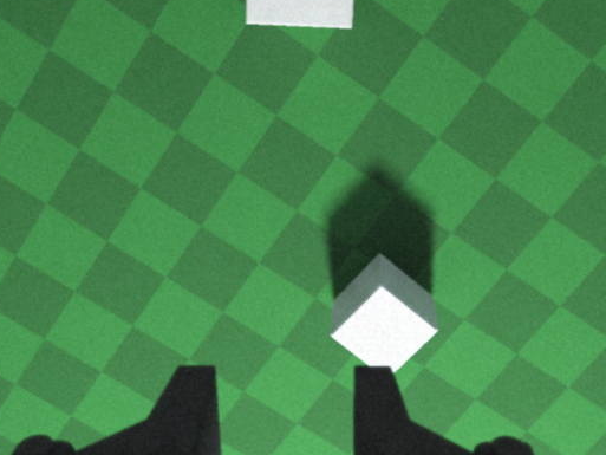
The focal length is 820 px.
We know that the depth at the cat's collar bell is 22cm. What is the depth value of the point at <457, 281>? 47.3cm
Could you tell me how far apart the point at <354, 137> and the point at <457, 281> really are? 10.5cm
